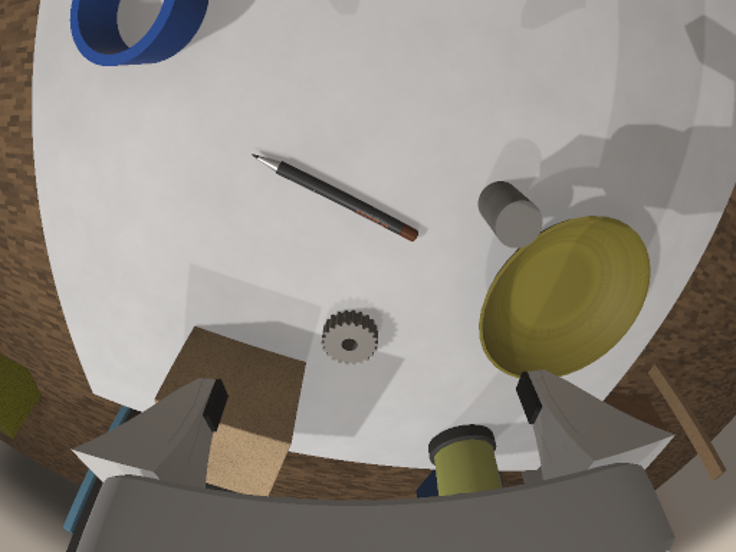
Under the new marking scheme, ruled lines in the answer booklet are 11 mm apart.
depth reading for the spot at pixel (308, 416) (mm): 401
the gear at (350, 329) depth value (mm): 306
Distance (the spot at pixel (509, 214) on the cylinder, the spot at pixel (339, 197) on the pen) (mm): 119
